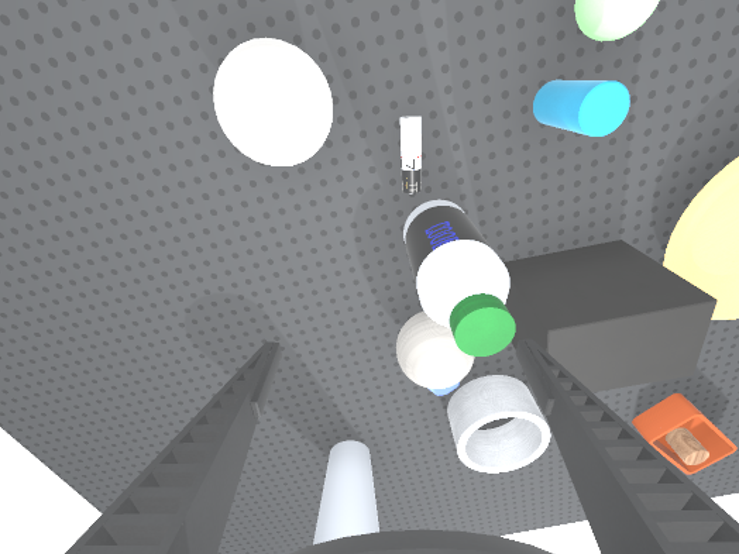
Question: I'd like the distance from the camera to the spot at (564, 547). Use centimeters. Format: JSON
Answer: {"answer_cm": 200}

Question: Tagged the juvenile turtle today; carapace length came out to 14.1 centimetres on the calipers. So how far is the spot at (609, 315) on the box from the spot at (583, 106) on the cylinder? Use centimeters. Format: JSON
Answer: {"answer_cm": 12.4}

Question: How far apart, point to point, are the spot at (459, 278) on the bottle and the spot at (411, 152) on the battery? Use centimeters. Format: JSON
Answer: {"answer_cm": 10.7}

